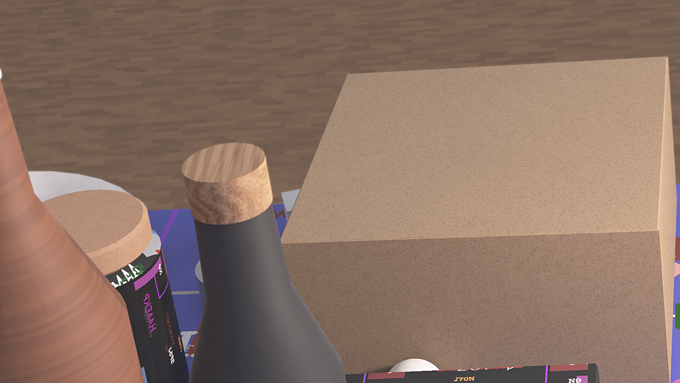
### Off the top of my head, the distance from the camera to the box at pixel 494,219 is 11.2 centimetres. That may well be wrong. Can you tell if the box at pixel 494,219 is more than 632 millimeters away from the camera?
Yes.

